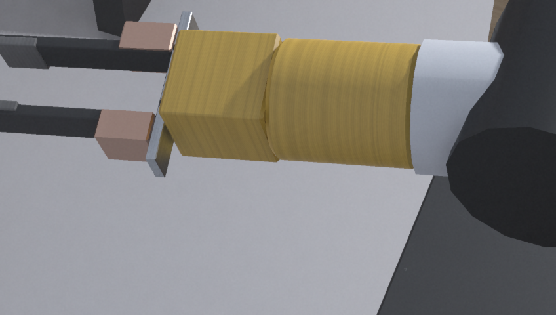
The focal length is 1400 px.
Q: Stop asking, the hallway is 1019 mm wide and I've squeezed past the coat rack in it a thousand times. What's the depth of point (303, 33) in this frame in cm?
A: 241.7
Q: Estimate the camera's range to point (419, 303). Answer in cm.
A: 103.9
